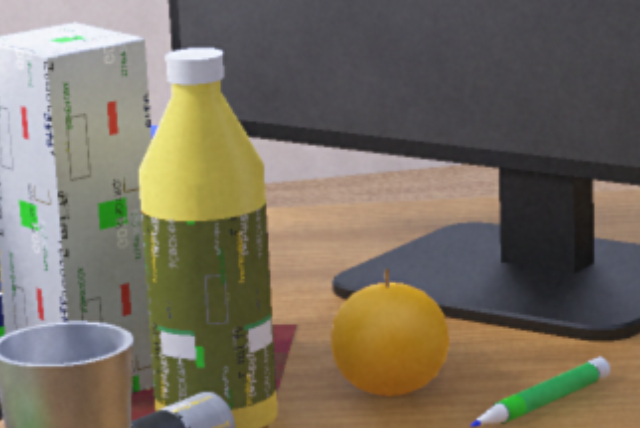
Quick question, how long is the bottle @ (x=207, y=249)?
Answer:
0.18 metres
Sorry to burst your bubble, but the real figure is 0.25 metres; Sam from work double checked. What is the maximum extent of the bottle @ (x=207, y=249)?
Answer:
0.25 metres
